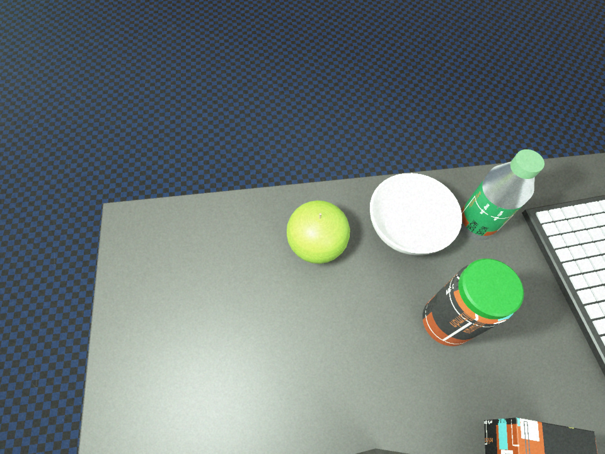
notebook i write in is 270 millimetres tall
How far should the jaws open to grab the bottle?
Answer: About 53 millimetres.
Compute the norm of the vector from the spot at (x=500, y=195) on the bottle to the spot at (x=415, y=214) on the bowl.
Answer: About 124 millimetres.
